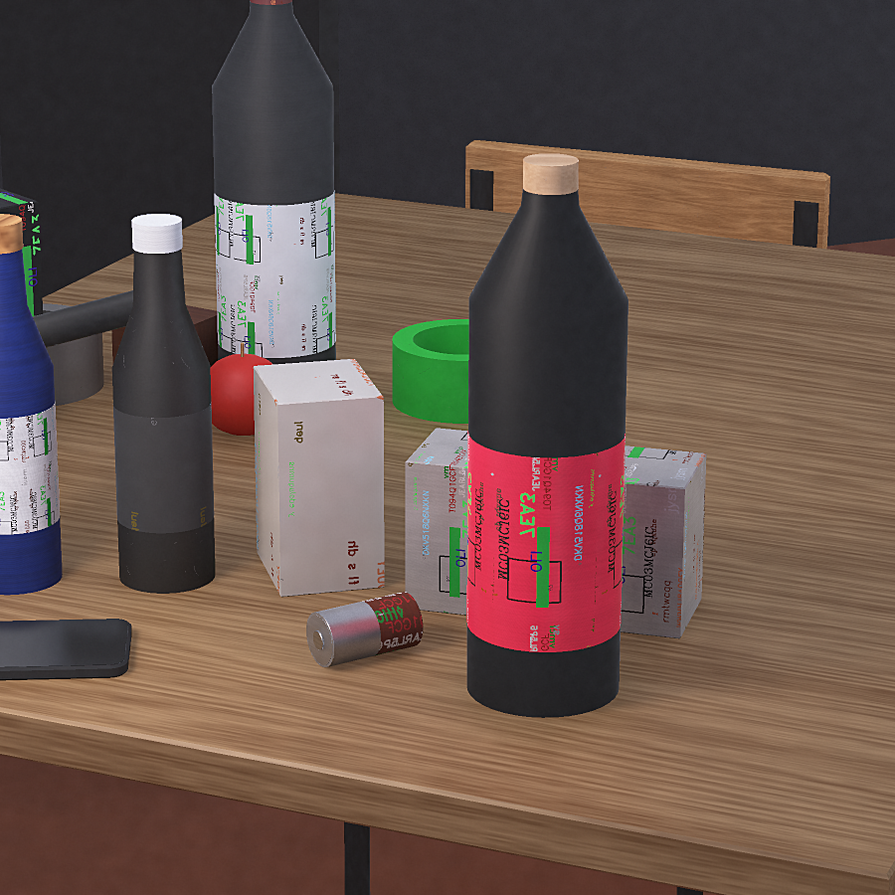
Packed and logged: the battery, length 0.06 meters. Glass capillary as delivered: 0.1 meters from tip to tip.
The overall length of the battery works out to 0.06 meters.
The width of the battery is 0.03 meters.
